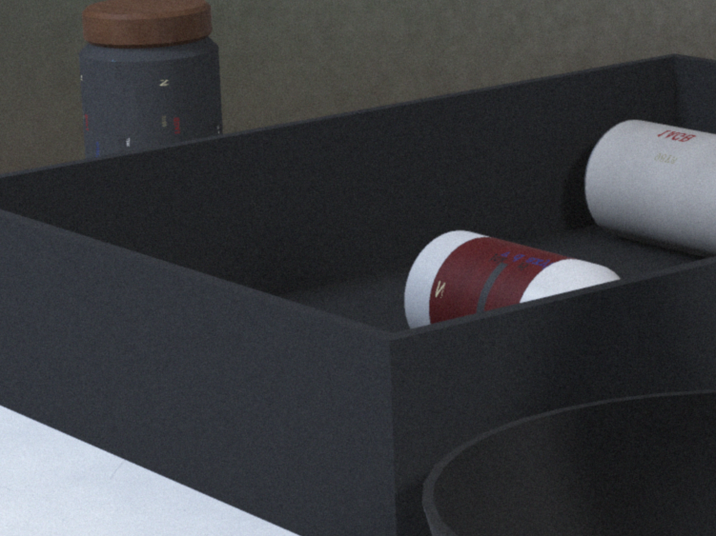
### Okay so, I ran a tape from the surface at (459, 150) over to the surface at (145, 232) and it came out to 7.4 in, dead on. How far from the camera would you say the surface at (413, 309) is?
45.6 in

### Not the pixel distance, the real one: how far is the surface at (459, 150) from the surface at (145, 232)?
7.4 in

